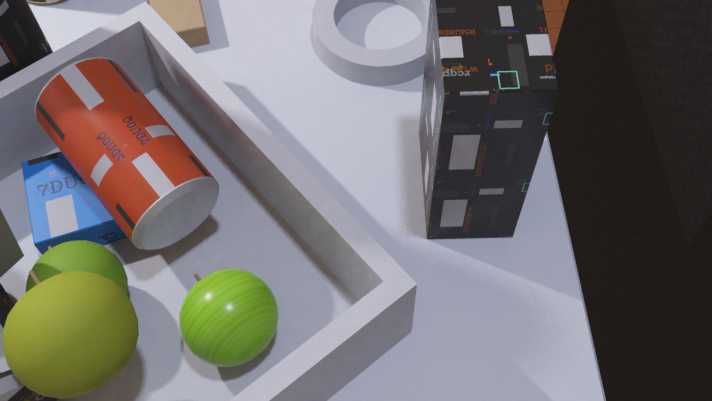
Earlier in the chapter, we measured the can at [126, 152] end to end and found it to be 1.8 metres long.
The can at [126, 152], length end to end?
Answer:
Roughly 0.133 metres. The 1.8 metres figure must have the wrong number or unit.
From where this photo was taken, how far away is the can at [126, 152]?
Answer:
0.479 metres.
